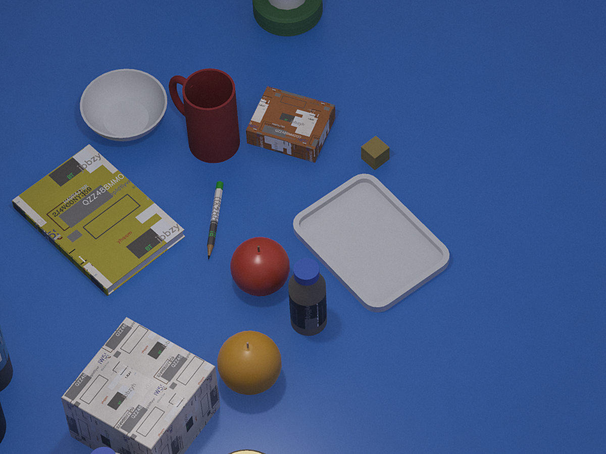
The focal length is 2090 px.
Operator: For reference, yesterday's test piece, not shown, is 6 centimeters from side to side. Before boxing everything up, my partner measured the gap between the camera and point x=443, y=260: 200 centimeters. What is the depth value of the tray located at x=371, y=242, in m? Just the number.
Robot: 2.02
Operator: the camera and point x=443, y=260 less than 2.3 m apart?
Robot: Yep
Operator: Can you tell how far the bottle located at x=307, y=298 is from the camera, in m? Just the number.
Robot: 1.91
